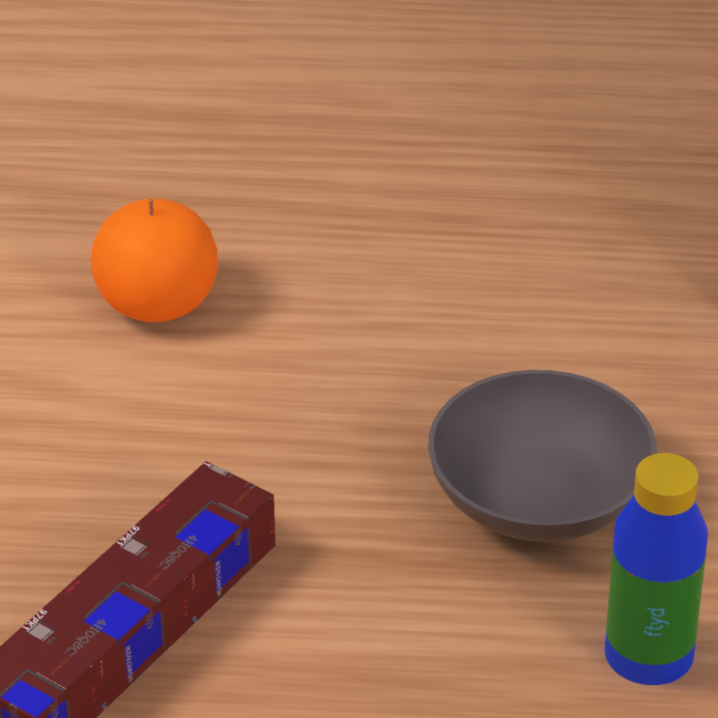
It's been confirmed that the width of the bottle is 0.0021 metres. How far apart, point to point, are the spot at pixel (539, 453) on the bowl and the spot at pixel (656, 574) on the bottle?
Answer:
0.19 metres
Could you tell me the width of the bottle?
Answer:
Roughly 0.04 metres. The 0.0021 metres figure must have the wrong number or unit.
